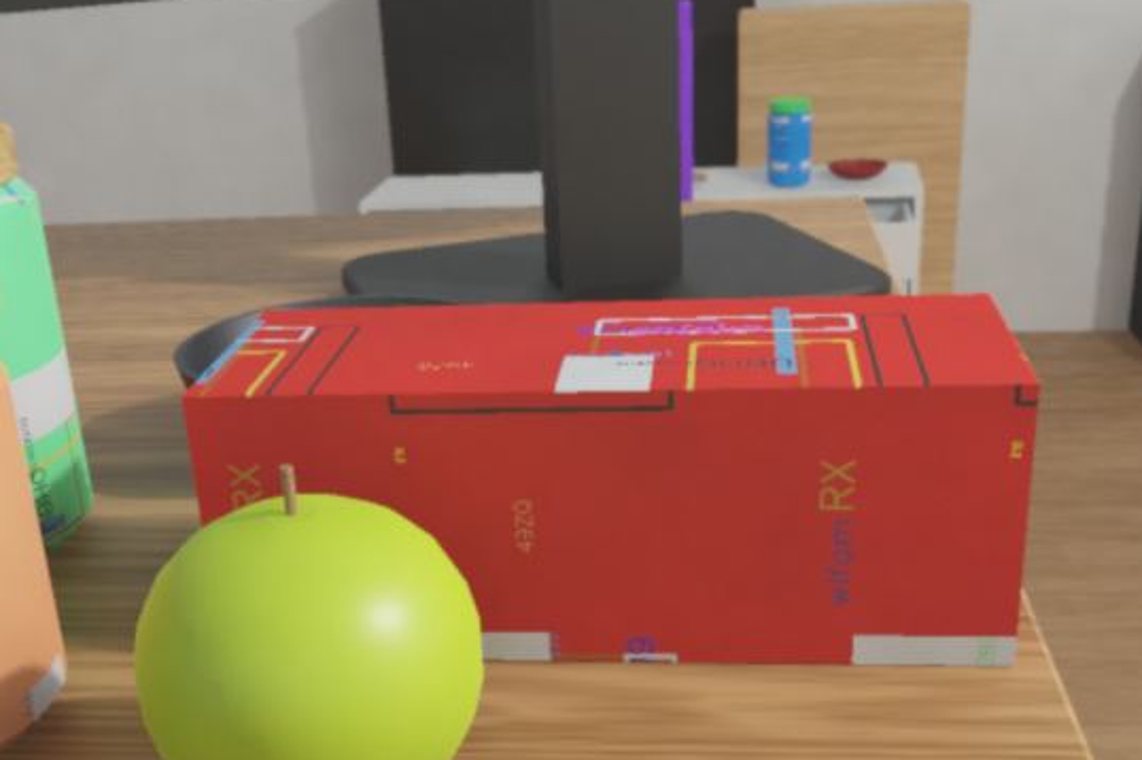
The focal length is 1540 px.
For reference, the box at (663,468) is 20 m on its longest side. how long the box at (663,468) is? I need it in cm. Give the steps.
20 m can't be right, so I'll go by the picture.
Distance from the camera ≈ 36.0 cm
Edges: (196, 479), (1030, 479)
Apparent span = 1030 - 196 = 834 px
True span = distance from the camera × apparent span / focal length = 36.0 × 834 / 1540 = 19.5 cm
